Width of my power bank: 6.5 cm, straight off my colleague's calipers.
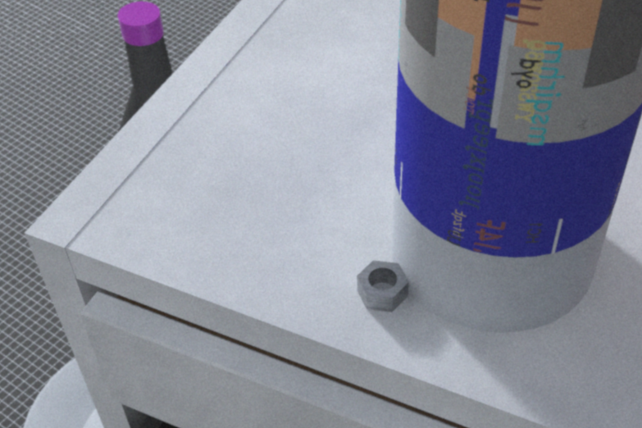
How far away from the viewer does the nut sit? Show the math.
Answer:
True span: about 1.8 cm
Endpoints: (357, 283), (407, 288)
Span in the image = sqrt((407 - 357)^2 + (288 - 283)^2) = 50 px
Focal length: about 940 px
Depth = focal length * true span / span in the image = 940 * 1.8 / 50 = 33.8 cm
